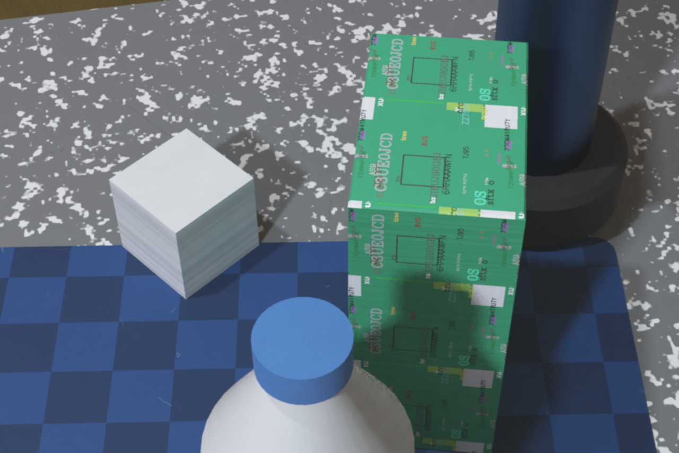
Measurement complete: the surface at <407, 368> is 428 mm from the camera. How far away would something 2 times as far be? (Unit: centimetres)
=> Going by the figure you gave, it's 85.6 cm.
